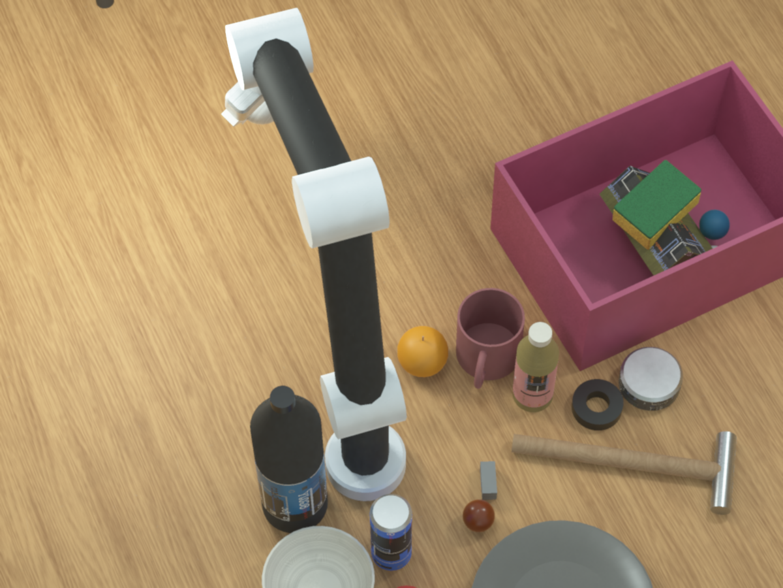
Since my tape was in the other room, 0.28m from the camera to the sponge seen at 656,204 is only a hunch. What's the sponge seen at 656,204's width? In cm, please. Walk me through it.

Distance: about 268.3 cm
Opposite edges: (638, 184), (674, 223)
Span in pixels = sqrt((674 - 638)^2 + (223 - 184)^2) = 53 px
Focal length: about 1960 px
Physical span = distance * span in pixels / focal length = 268.3 * 53 / 1960 = 7.3 cm
